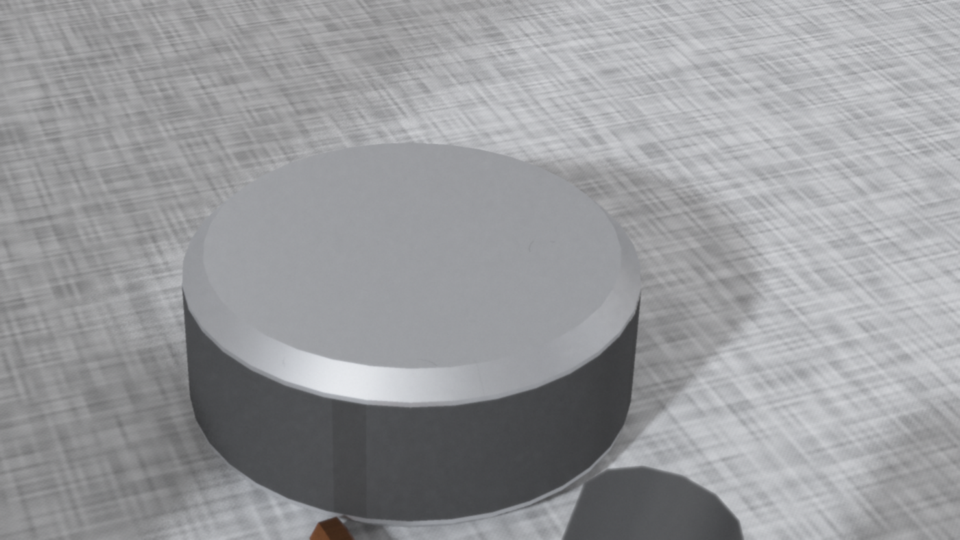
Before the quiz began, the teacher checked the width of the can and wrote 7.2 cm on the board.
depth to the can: 27.9 cm
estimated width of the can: 7.2 cm
